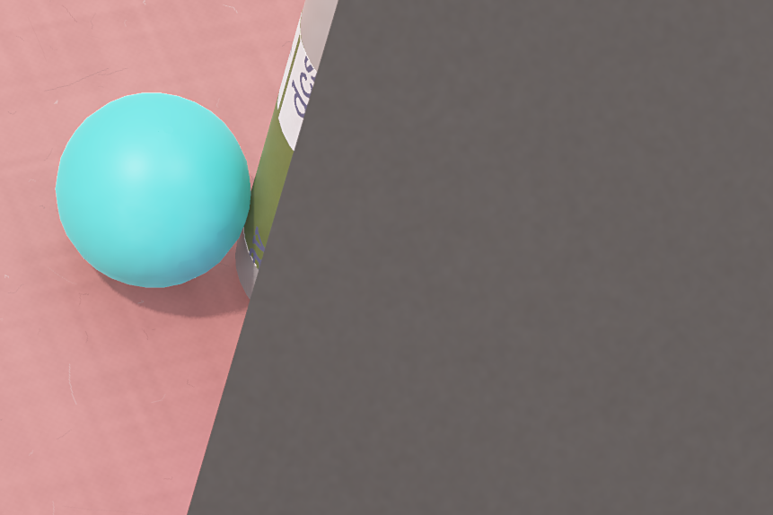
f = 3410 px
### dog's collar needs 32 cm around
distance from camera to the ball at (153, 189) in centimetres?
97

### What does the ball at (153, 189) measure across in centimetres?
6

